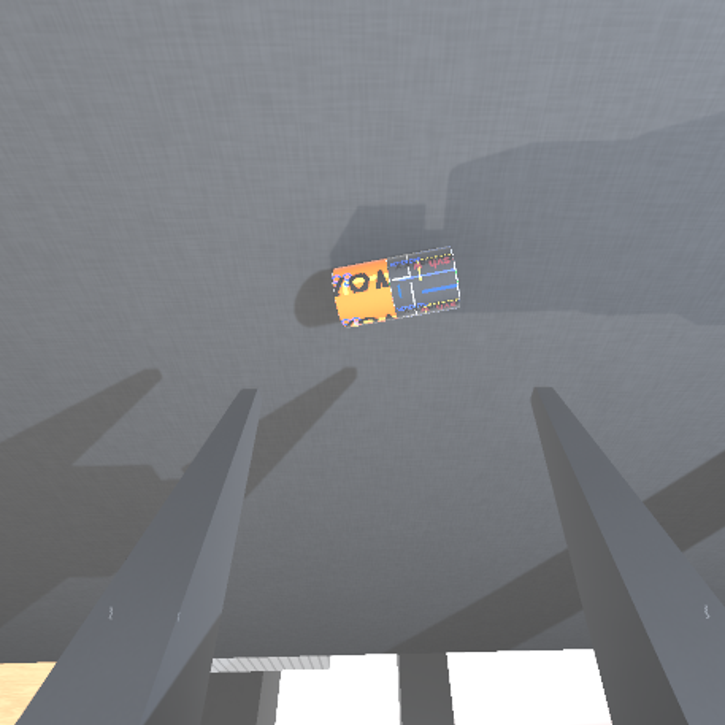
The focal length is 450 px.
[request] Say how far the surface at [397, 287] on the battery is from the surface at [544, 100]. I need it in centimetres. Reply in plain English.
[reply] About 8.3 cm.
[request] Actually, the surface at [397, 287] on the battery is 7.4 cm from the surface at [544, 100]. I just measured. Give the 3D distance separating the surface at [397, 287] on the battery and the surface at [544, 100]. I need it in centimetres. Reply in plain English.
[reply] Straight line: 7.4 cm.
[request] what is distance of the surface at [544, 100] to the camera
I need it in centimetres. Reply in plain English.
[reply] The camera is 13.4 cm from the surface at [544, 100].
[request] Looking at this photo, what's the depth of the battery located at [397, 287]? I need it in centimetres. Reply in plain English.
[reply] It's 15.8 cm away.
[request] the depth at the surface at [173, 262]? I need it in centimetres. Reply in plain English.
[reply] 17.6 cm from the camera.
